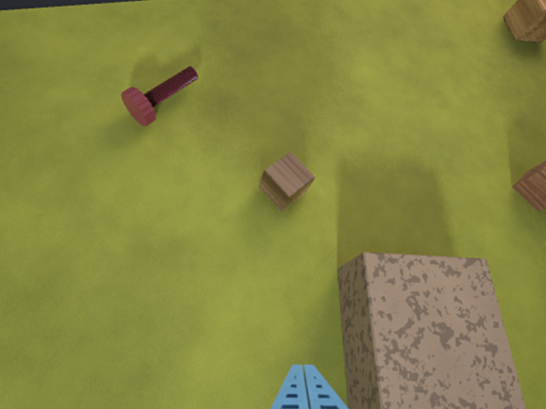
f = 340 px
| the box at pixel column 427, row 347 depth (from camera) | 15.8 cm |
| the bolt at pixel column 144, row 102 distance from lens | 20.5 cm |
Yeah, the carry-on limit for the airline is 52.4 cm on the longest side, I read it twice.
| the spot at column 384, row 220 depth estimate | 22.7 cm |
